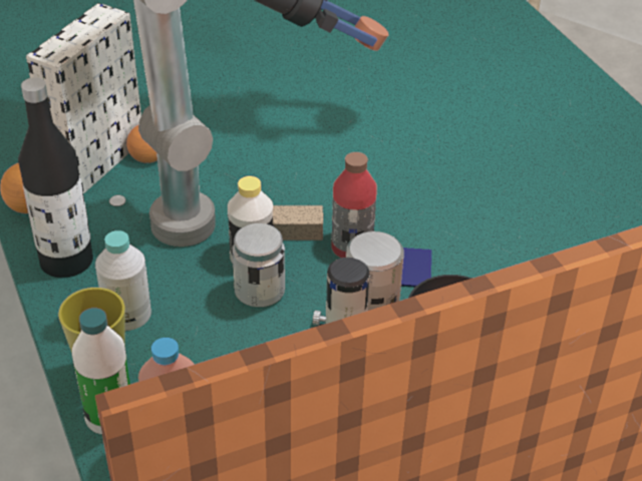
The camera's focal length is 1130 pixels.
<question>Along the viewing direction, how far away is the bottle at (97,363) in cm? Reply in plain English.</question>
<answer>The bottle at (97,363) has a depth from the camera of 128.8 centimeters.</answer>
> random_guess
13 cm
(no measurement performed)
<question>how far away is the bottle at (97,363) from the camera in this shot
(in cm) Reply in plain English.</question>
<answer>The depth at the bottle at (97,363) is 128.8 centimeters.</answer>
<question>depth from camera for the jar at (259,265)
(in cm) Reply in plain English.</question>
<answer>The jar at (259,265) sits 147.9 centimeters from the camera.</answer>
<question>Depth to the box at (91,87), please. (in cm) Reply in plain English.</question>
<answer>The z-distance from the camera to the box at (91,87) is 162.8 centimeters.</answer>
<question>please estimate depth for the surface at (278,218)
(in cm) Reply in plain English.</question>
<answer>In camera coordinates, the surface at (278,218) has a depth of 162.2 centimeters.</answer>
